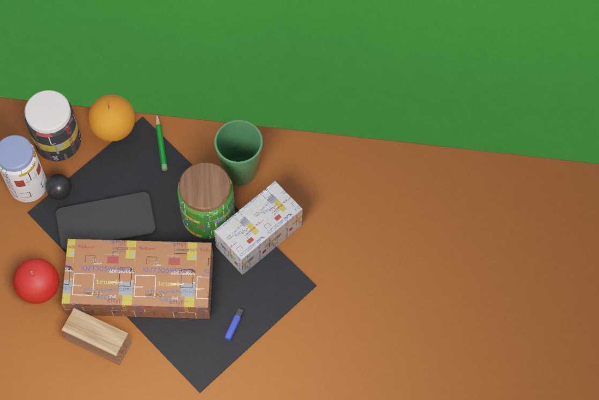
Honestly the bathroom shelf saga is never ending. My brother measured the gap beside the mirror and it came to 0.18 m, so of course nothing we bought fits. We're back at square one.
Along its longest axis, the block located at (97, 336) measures 0.1 m.
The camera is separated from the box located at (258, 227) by 2 m.
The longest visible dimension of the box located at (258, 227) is 0.14 m.
